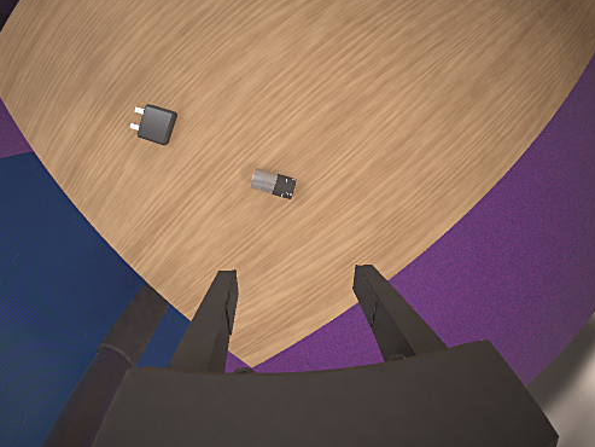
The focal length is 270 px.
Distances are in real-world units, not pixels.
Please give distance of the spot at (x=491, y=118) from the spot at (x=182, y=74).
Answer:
Roughly 441 mm.
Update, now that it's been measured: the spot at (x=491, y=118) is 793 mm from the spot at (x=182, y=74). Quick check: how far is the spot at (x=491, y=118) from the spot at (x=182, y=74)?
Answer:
793 mm.
